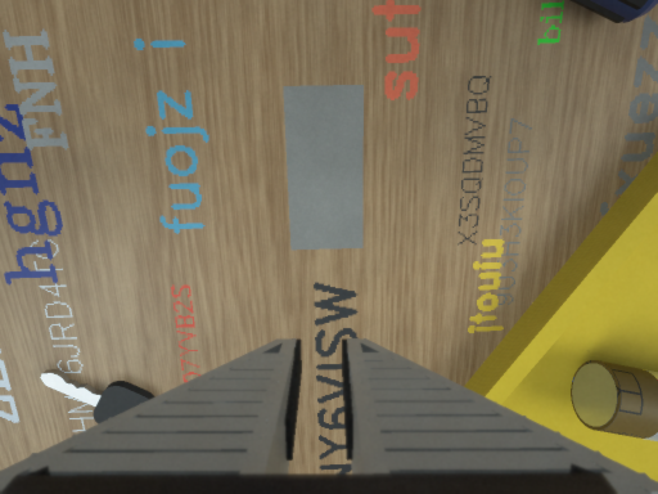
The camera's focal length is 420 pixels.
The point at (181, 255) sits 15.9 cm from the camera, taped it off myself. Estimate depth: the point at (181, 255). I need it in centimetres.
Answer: 15.9
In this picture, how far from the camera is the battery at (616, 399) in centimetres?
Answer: 15.2
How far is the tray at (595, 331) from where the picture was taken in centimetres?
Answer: 17
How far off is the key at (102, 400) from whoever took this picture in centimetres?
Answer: 17.1
